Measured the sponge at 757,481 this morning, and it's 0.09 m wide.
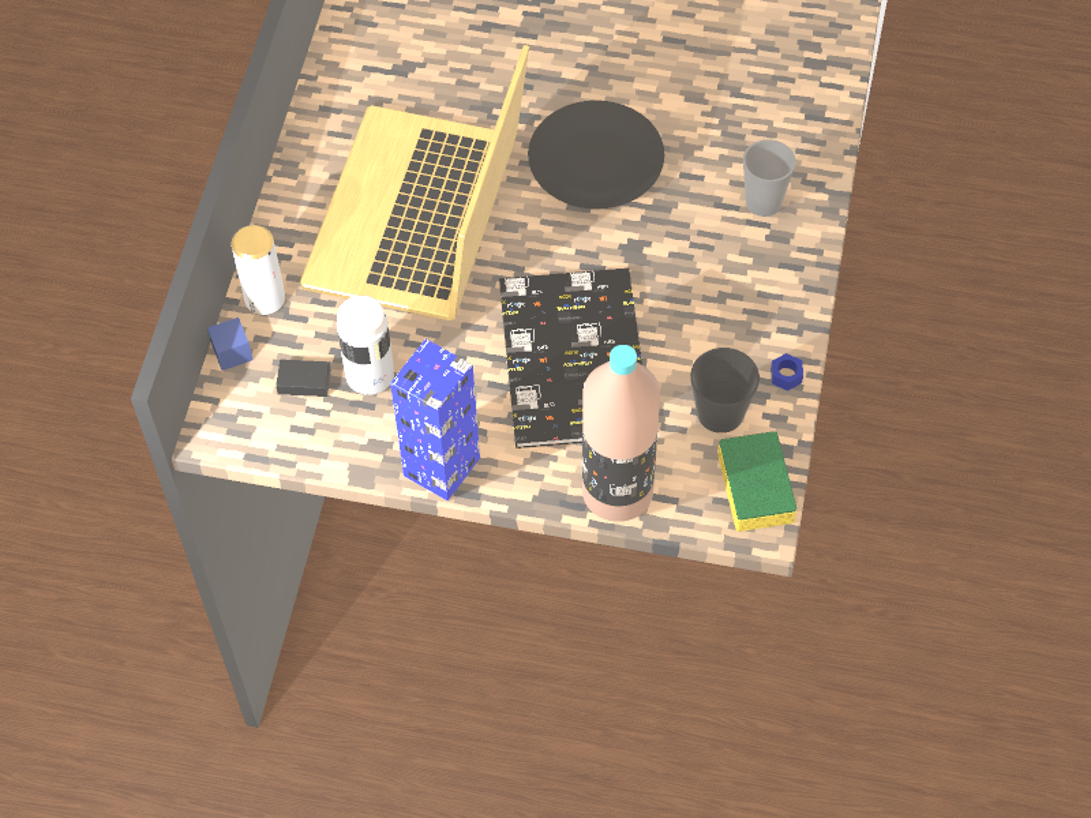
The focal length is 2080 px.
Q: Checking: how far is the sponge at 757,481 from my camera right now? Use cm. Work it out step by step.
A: Actual size ≈ 9.0 cm, as given
Endpoints: (725, 488), (786, 473)
Apparent size = sqrt((786 - 725)^2 + (488 - 473)^2) = 63 px
Depth = focal length * actual size / apparent size = 2080 * 9.0 / 63 = 297.1 cm
